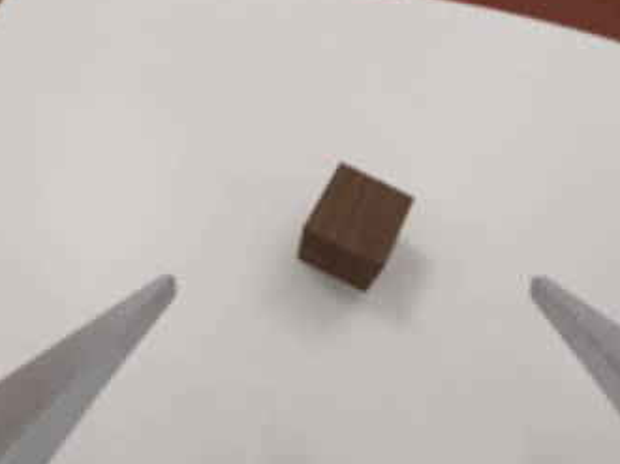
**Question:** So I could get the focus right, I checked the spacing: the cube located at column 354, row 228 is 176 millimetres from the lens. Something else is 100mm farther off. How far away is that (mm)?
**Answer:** 276mm

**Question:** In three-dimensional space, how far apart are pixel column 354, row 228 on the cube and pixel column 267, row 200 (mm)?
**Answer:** 55mm

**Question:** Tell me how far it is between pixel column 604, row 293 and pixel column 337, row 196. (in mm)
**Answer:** 156mm

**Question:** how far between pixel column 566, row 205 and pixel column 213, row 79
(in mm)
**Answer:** 209mm

